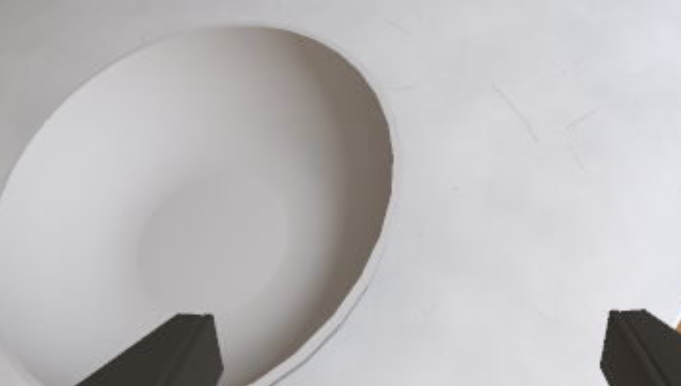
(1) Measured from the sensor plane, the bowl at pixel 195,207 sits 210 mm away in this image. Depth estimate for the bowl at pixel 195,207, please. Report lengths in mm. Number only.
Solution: 210
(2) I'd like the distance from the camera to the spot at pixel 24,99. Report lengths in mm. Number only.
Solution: 282
